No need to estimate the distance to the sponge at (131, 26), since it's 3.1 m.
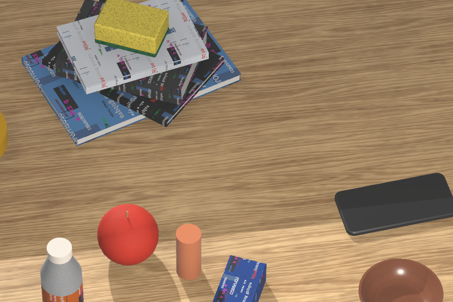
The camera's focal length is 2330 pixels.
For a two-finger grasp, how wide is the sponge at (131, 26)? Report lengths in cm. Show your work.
Depth = 310.0 cm (as stated)
Edges: (125, 50), (137, 4)
Span in pixels = √((137 - 125)² + (50 - 4)²) = 48 px
Actual span = depth · span in pixels / focal length = 310.0 · 48 / 2330 = 6.4 cm
